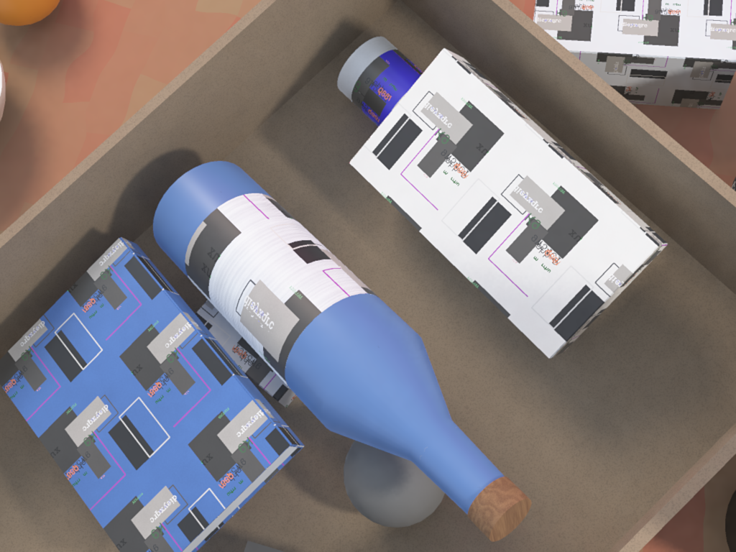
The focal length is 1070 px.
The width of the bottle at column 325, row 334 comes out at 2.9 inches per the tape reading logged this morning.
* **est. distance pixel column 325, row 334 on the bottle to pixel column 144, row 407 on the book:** 5.7 inches.
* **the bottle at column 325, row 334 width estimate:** 2.9 inches.
